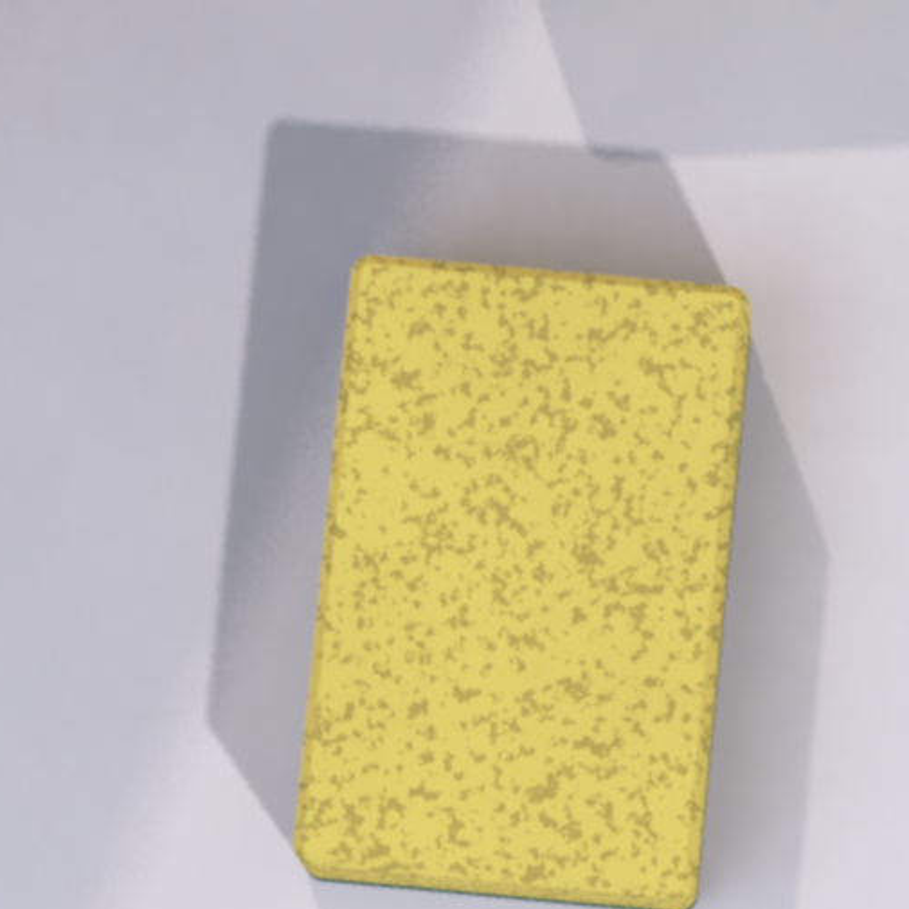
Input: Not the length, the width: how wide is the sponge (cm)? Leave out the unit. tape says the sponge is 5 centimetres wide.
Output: 5
